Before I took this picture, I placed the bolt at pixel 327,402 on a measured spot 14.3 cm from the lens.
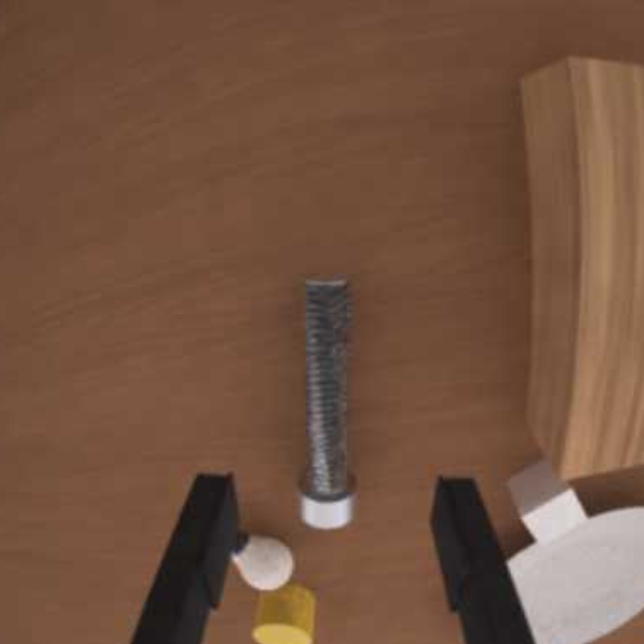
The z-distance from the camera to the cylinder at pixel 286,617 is 18.3 cm.
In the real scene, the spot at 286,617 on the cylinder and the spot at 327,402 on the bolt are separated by 12.8 cm, point to point.
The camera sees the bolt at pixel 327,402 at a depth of 14.3 cm.
